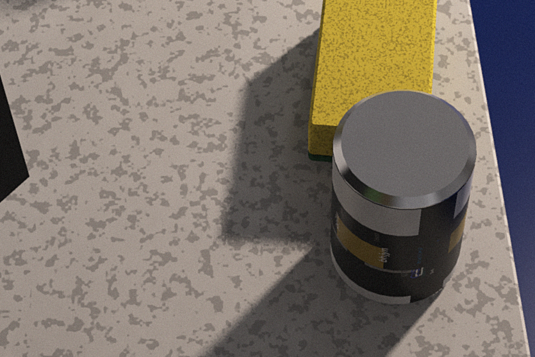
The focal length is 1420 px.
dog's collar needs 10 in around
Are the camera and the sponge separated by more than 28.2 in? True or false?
True
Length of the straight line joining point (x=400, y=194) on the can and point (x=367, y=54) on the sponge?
6.4 in
